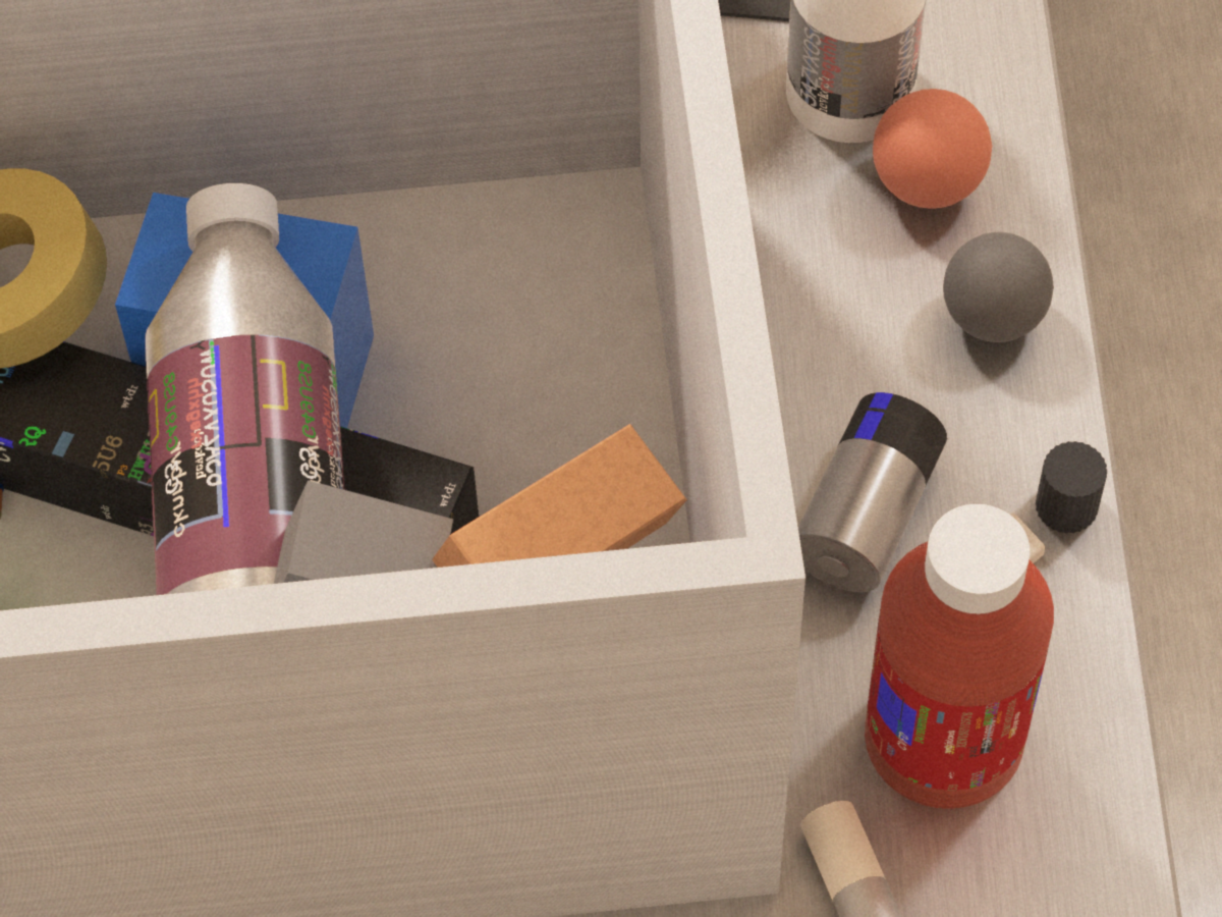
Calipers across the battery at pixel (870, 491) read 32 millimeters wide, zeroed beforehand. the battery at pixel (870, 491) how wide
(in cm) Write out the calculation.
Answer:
Actual size = 3.2 cm (given)
Answer: 3.2 cm
